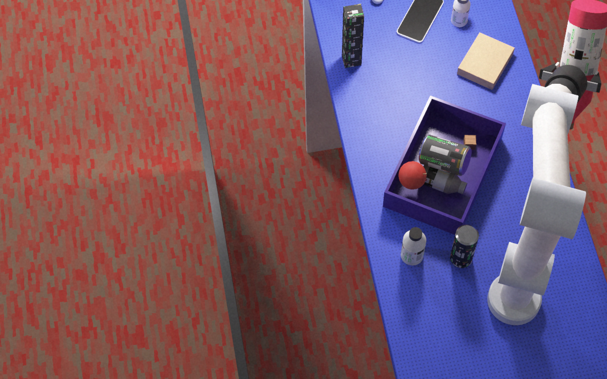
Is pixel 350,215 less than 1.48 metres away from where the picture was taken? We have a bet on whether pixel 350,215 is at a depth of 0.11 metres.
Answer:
No
